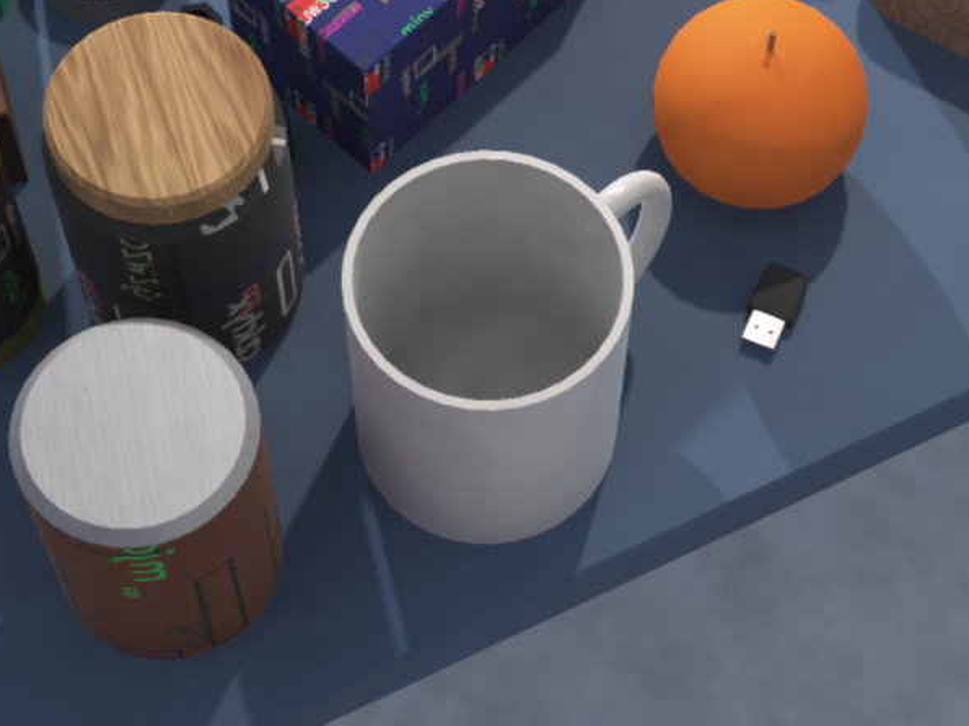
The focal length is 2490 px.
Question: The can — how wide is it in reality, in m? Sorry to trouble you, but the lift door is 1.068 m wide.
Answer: 0.071

